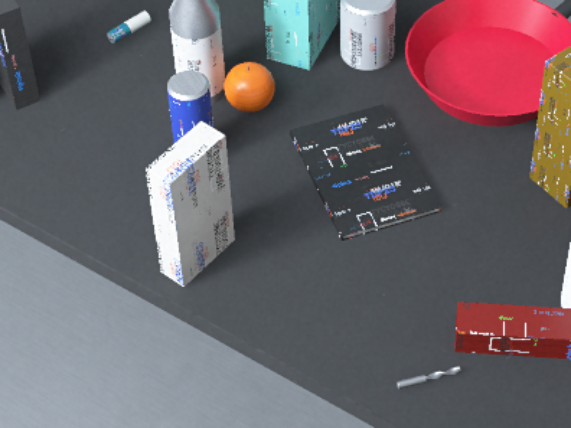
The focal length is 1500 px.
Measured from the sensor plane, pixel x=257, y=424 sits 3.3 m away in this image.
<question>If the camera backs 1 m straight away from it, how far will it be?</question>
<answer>4.3 m</answer>
